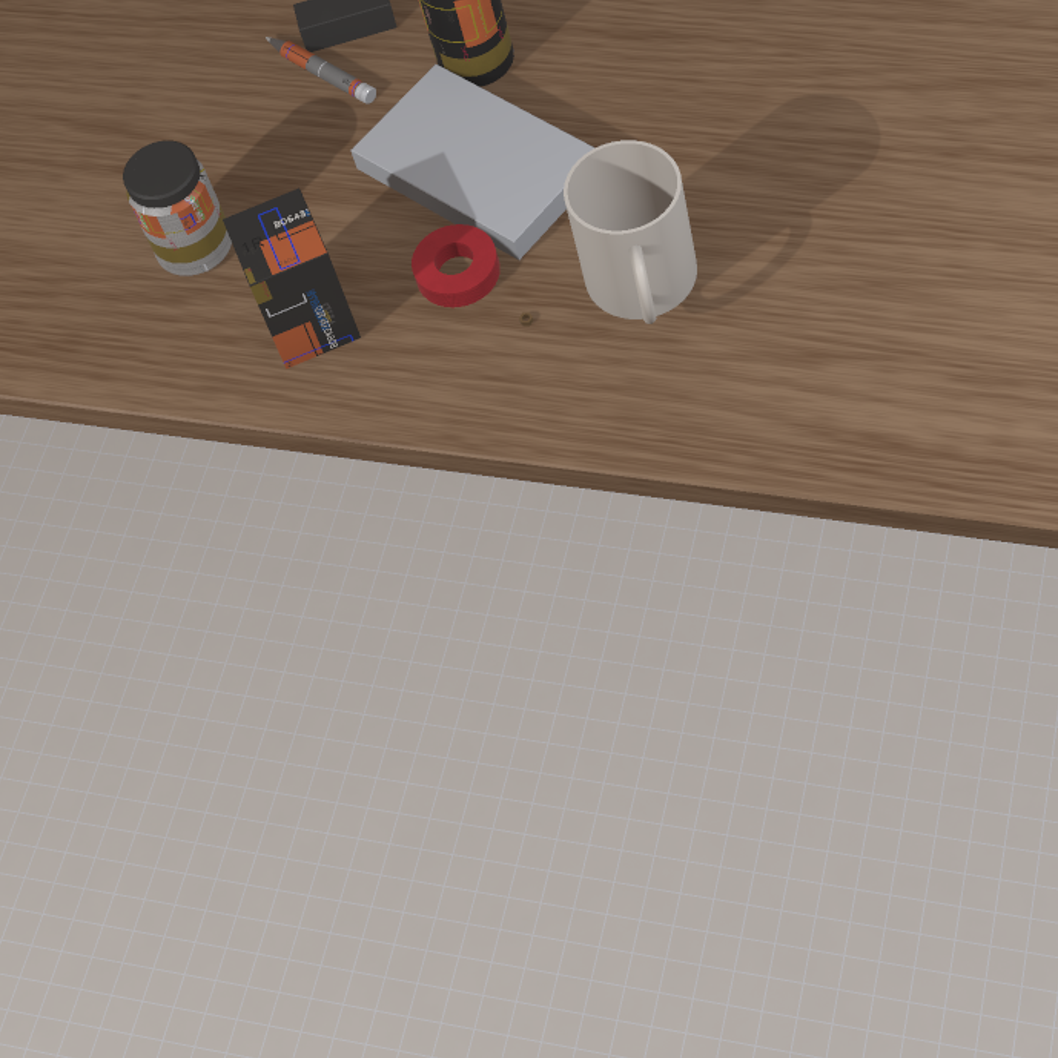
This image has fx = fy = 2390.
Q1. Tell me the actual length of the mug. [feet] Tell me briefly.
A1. Maybe 0.5 feet.

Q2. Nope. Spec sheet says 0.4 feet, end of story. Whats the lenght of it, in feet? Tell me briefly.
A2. 0.4 feet, as you mentioned.

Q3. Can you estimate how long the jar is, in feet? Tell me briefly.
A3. 0.3 feet end to end.

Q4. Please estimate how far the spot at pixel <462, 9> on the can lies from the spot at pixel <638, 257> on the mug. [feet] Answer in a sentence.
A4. It comes to 0.8 feet.

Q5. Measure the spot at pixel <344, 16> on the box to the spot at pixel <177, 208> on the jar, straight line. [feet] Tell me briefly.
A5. 0.8 feet

